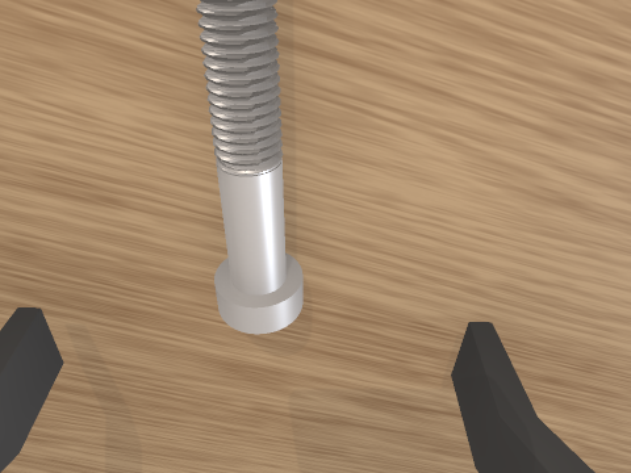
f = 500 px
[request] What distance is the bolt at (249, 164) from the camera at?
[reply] 8.3 cm
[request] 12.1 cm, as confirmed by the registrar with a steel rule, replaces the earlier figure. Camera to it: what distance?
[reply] 12.1 cm
